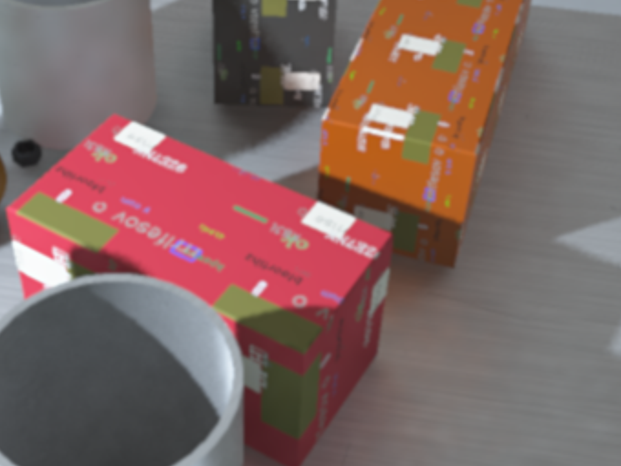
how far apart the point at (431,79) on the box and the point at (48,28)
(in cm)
17.5 cm
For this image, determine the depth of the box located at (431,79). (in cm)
50.1 cm
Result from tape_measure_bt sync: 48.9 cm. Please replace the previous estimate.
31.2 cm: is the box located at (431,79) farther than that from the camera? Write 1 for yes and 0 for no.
1
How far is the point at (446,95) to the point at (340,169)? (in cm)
5.5 cm
